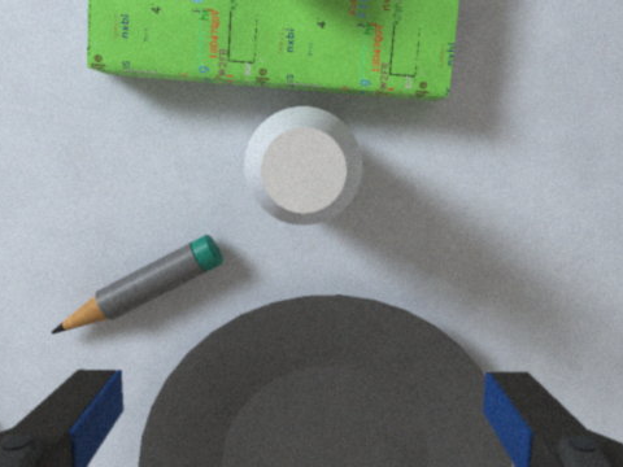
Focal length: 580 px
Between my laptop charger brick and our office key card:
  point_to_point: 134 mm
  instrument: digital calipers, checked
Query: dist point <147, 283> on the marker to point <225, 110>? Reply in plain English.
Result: It's about 102 mm.
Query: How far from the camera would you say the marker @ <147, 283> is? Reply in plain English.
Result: 310 mm, roughly.
